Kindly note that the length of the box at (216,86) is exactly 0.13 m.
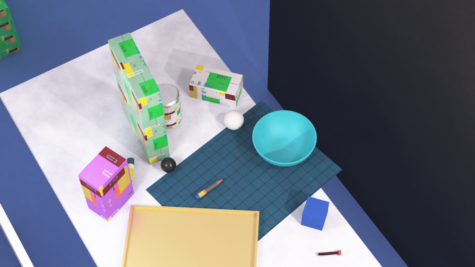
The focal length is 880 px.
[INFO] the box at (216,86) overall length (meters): 0.13
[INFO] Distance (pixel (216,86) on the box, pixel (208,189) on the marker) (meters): 0.28
